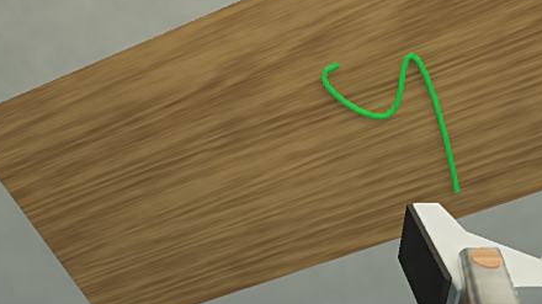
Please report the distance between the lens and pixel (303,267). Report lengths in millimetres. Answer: 465 mm.
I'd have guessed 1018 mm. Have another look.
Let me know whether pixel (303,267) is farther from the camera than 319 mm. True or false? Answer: True.
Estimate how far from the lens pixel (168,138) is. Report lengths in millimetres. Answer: 399 mm.
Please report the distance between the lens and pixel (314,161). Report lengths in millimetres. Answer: 416 mm.
